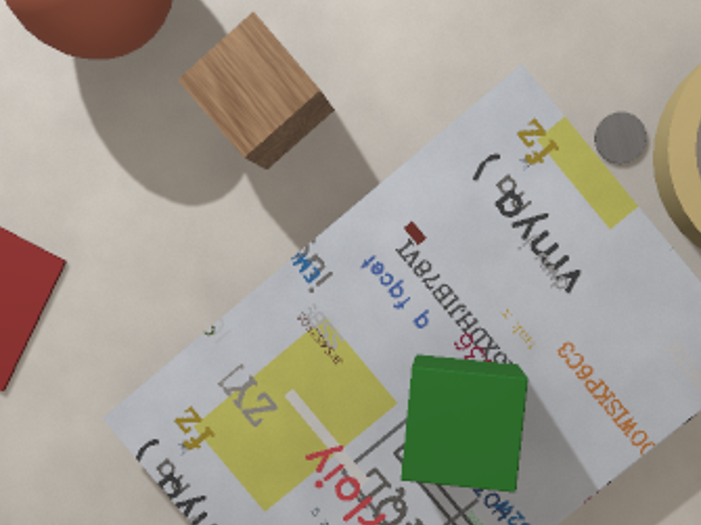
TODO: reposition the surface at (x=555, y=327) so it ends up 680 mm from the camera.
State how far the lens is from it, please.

Seen from the camera, the surface at (x=555, y=327) lies at a depth of 327 mm.

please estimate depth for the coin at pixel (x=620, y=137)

The camera is separated from the coin at pixel (x=620, y=137) by 342 mm.

